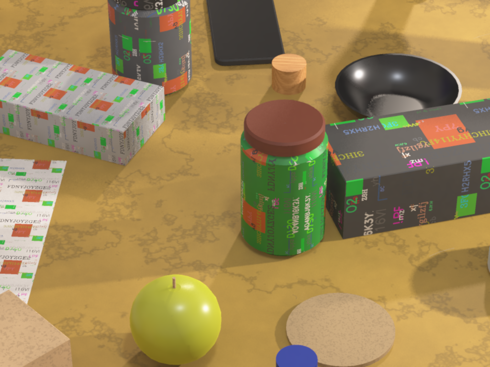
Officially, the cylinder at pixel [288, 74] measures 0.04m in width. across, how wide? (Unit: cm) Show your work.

Real span ≈ 4.0 cm, as given
So the width is 4.0 cm.
